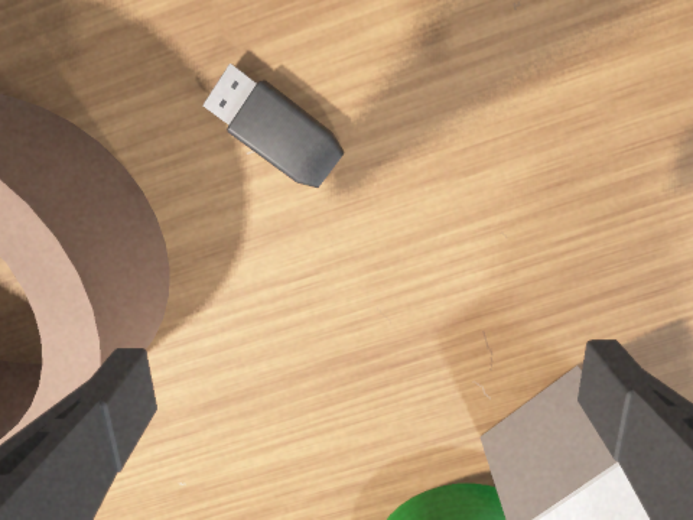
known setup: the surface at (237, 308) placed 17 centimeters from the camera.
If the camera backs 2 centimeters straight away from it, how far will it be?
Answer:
That comes to 19 centimeters.
